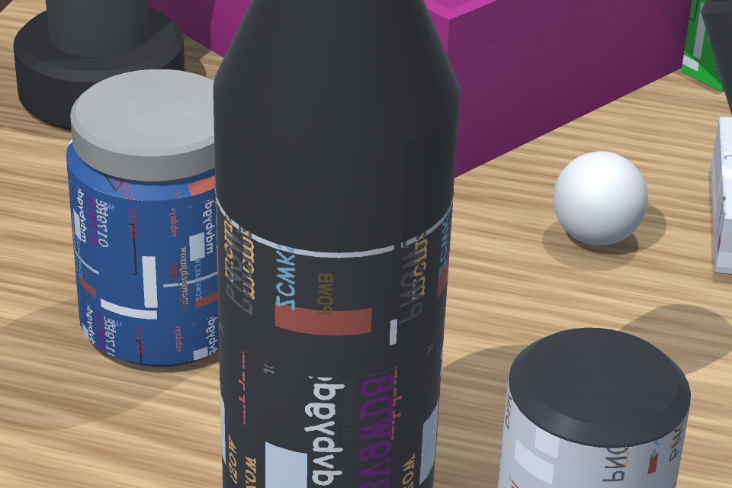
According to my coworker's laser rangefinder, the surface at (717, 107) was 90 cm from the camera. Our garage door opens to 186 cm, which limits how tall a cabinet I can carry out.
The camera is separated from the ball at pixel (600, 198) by 76 cm.
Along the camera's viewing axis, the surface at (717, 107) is 90 cm out.
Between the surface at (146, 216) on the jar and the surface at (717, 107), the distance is 36 cm.
